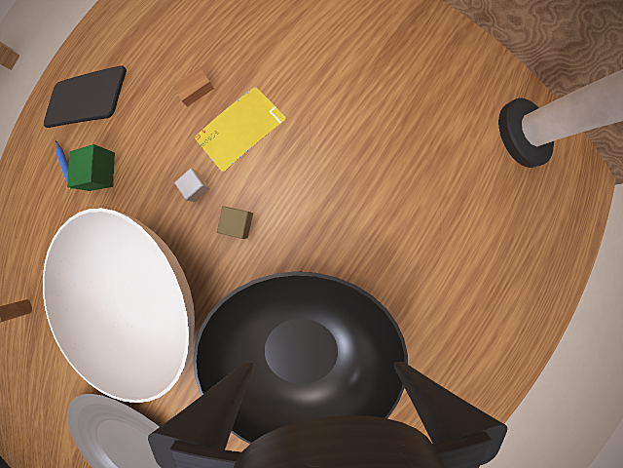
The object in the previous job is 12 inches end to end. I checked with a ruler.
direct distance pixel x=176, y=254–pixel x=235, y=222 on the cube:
3.3 inches
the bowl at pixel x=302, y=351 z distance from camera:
10.8 inches
